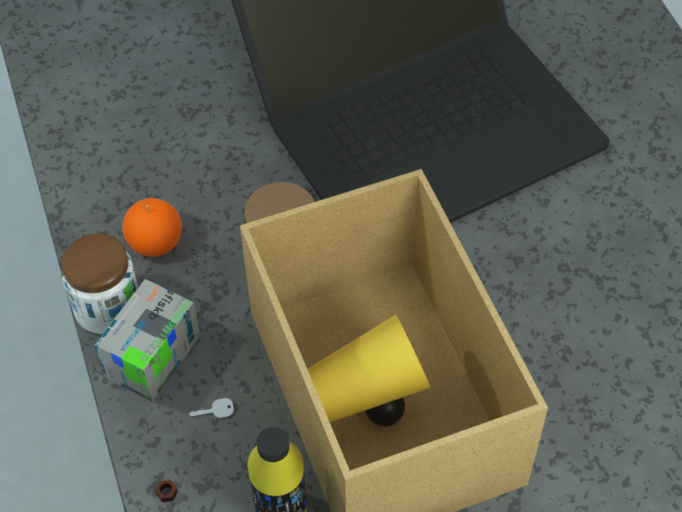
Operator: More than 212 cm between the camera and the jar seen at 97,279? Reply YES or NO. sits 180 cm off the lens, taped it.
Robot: NO
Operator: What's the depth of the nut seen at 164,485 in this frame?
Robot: 175 cm
